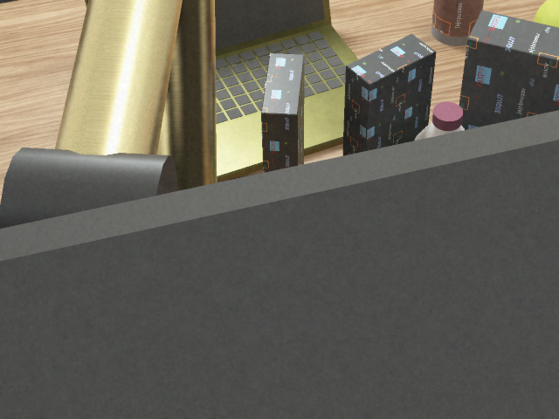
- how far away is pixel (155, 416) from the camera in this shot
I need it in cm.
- 62 centimetres
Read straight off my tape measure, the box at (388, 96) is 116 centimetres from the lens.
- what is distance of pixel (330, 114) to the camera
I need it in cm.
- 134 centimetres
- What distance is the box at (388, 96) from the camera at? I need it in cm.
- 116 centimetres
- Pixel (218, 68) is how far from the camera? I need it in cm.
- 141 centimetres
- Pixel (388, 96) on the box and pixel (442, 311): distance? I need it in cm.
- 56 centimetres
